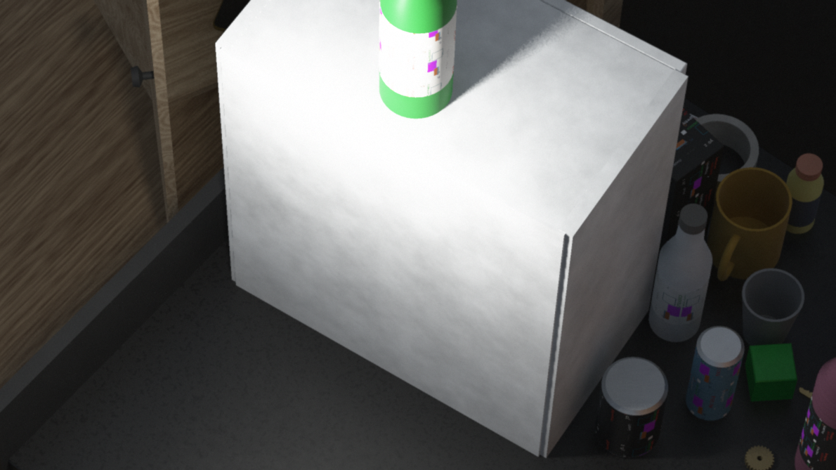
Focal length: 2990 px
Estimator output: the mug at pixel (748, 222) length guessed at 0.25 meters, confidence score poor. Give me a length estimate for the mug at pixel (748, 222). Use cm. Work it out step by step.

Depth ≈ 349.4 cm
Edge pixels: (738, 277), (760, 168)
Span in pixels = √((760 - 738)² + (277 - 168)²) = 111 px
Actual span = depth · span in pixels / focal length = 349.4 · 111 / 2990 = 13.0 cm
